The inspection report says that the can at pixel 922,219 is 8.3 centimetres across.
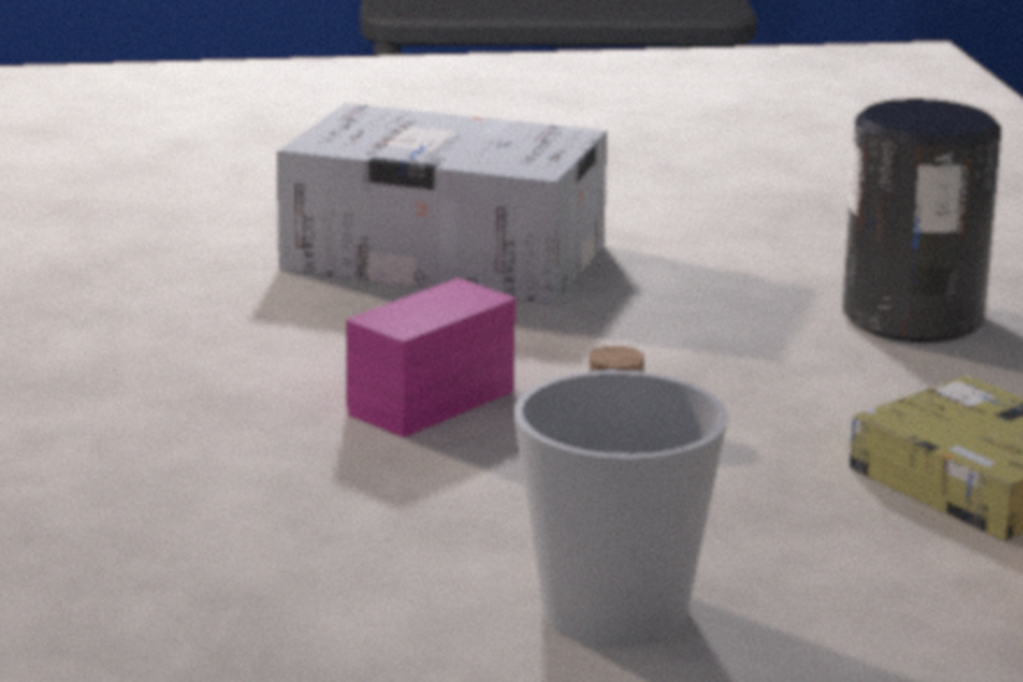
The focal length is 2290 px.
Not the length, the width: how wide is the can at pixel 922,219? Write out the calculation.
Actual size = 8.3 cm (as stated)
There's nothing to calculate: the width is 8.3 cm.
